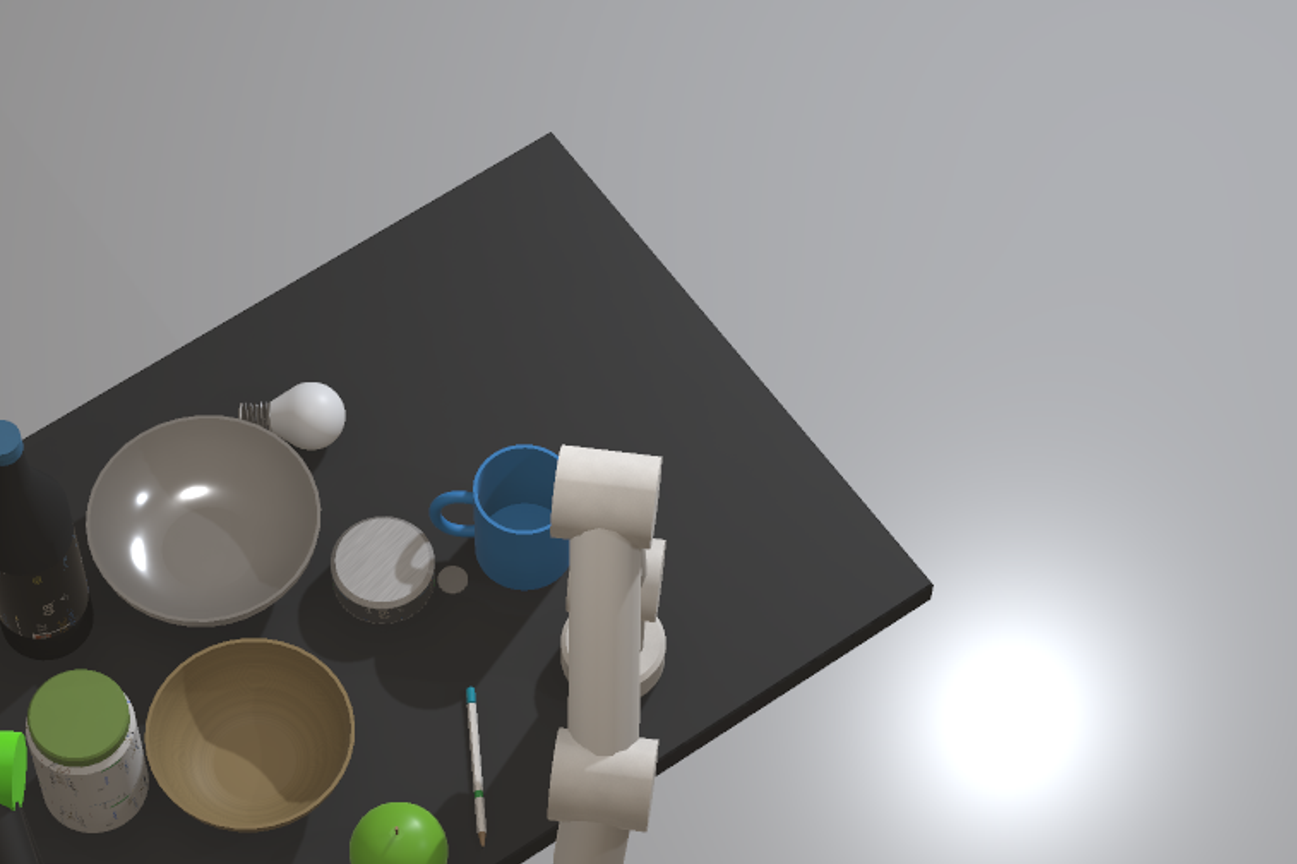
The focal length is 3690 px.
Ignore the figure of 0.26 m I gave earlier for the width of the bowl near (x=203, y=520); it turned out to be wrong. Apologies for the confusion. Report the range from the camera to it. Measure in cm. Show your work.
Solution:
Physical size ≈ 19.0 cm
Edges: (86, 521), (319, 521)
Apparent size = 319 − 86 = 233 px
Distance from the camera = focal length × physical size / apparent size = 3690 × 19.0 / 233 = 300.9 cm
